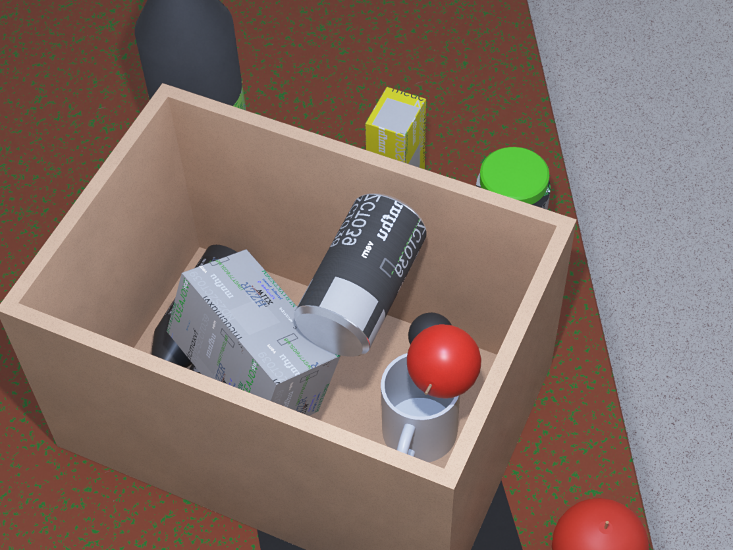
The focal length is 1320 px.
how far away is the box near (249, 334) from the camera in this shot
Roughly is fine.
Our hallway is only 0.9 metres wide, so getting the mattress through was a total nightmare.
about 1.06 metres
